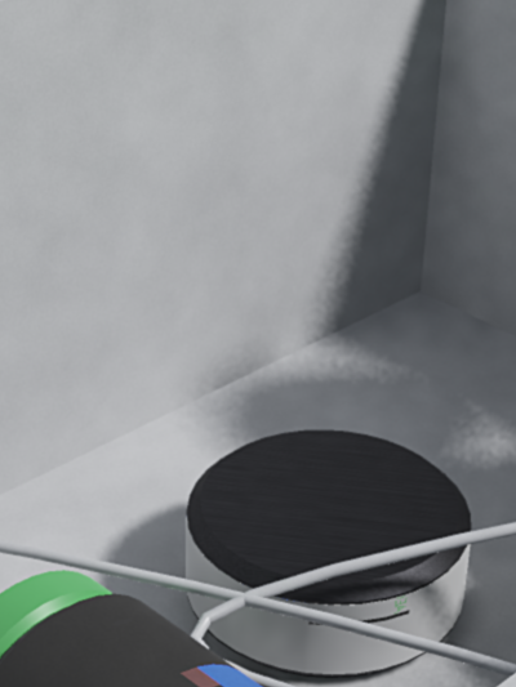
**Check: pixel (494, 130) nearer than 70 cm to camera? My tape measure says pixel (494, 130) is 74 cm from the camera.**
nope

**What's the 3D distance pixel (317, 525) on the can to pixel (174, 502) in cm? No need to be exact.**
9 cm

